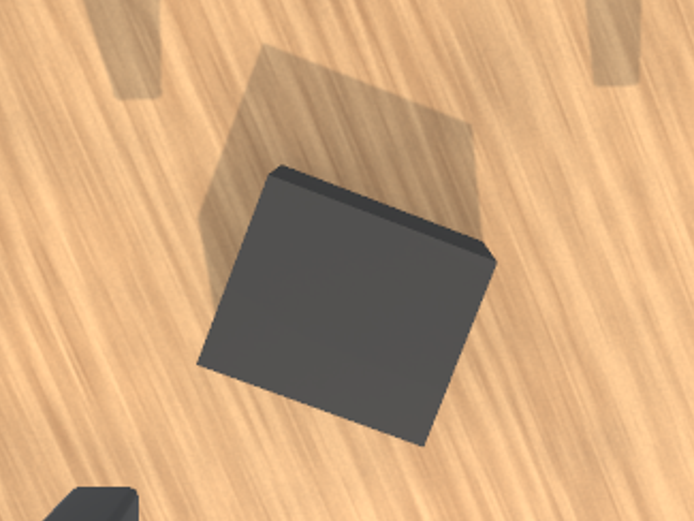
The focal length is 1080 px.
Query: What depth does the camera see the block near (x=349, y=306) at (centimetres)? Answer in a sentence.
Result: The camera is 18.6 centimetres from the block near (x=349, y=306).
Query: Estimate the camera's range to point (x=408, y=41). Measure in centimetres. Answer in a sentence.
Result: Point (x=408, y=41) sits about 20.4 centimetres away.
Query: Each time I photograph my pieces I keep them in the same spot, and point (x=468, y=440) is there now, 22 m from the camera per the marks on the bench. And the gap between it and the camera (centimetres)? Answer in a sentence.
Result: Roughly 21.6 centimetres. The 22 m figure must have the wrong number or unit.
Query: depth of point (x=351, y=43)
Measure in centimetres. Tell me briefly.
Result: Close to 20.5 centimetres.
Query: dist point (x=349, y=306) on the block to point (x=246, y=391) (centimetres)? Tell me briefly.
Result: Straight line: 4 centimetres.
